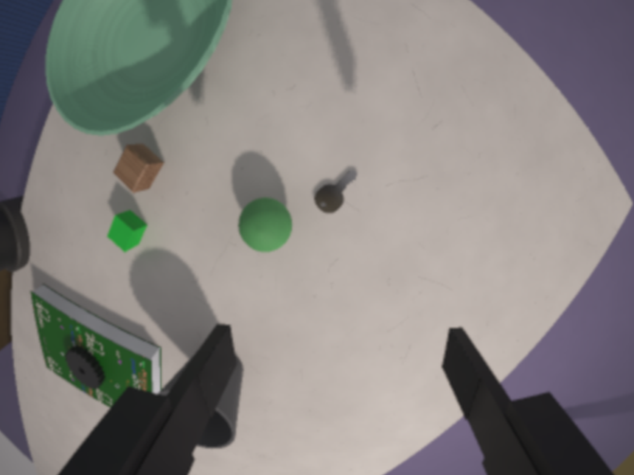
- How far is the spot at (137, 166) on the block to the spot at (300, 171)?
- 12.9 centimetres.
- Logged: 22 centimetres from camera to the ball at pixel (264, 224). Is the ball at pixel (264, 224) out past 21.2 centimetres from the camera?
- Yes.
